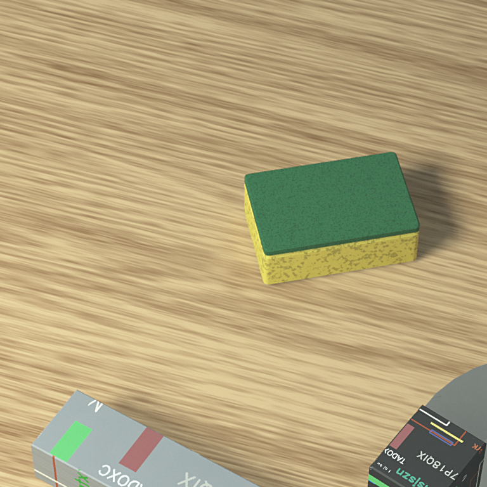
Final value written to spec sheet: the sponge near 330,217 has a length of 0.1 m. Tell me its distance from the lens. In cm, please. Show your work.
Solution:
Physical size = 10.0 cm, as given
Endpoints: (249, 230), (412, 204)
Size in pixels = sqrt((412 - 249)**2 + (230 - 204)**2) = 165 px
Focal length ~ 2080 px
Depth = focal length * physical size / size in pixels = 2080 * 10.0 / 165 = 126.1 cm
